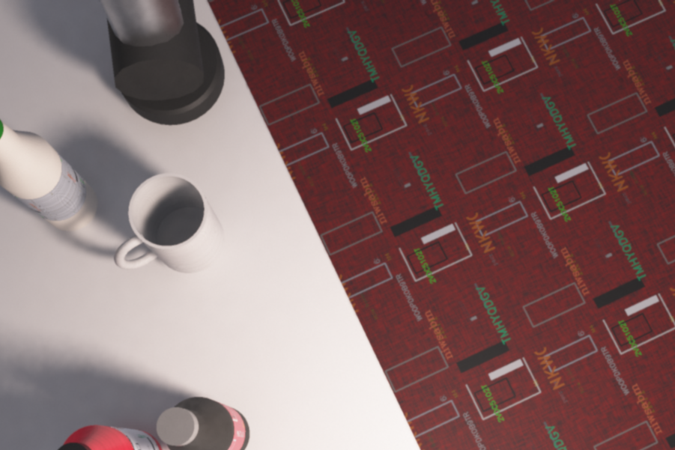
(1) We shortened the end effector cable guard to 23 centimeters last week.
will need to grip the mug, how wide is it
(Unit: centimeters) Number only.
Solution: 9.1
